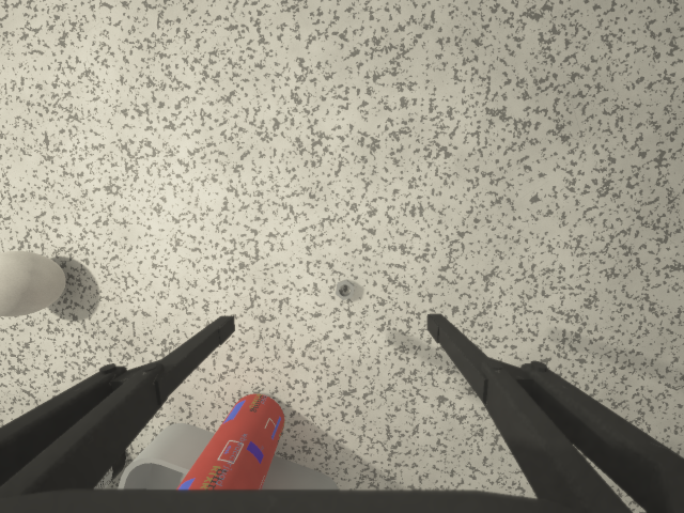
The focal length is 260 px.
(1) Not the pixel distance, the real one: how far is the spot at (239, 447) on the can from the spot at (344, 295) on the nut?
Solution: Close to 138 mm.
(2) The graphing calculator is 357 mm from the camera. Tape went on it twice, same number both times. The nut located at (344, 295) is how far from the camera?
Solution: Roughly 235 mm.
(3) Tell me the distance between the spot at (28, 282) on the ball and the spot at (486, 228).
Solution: Around 390 mm.
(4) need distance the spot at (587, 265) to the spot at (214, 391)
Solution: 368 mm
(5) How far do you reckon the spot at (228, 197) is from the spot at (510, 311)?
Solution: About 279 mm, straight-line.
